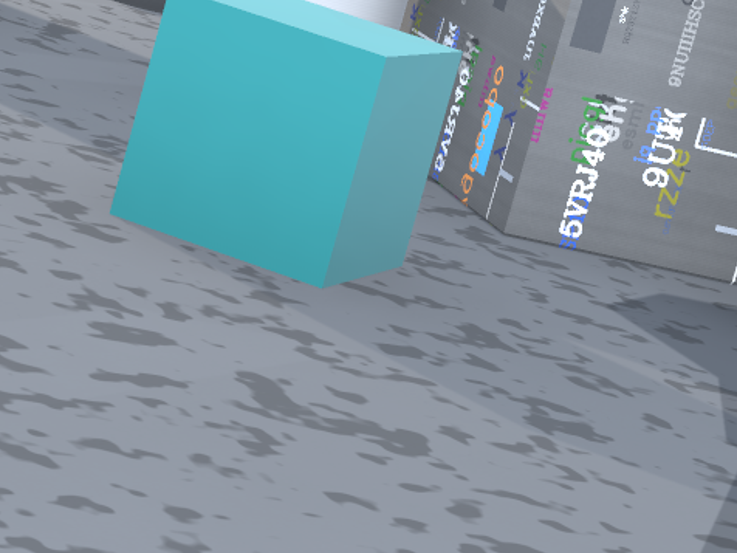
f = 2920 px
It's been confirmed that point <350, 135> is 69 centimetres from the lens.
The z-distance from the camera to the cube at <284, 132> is 70 centimetres.
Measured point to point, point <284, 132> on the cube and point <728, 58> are 19 centimetres apart.
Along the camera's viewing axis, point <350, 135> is 69 centimetres out.
